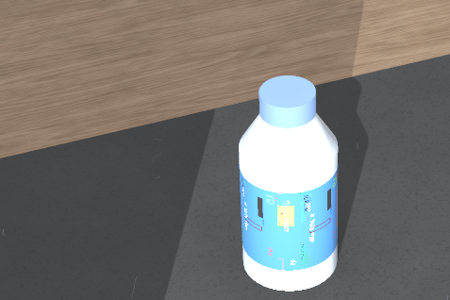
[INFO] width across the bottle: 5cm
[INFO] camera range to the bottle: 88cm
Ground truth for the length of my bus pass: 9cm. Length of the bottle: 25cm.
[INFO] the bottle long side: 25cm
